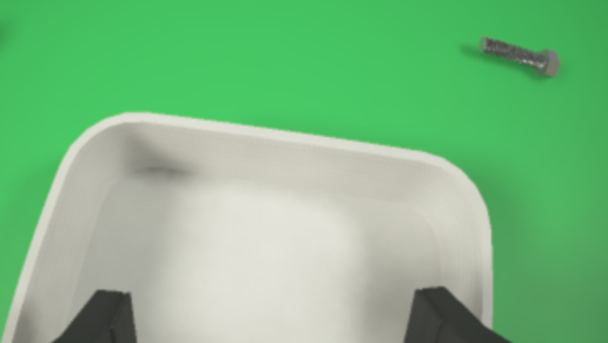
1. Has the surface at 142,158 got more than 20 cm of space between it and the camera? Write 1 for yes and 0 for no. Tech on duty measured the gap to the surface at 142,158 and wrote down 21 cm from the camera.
1
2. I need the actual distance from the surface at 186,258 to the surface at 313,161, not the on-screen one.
8 cm
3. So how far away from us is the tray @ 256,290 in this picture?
19.6 cm
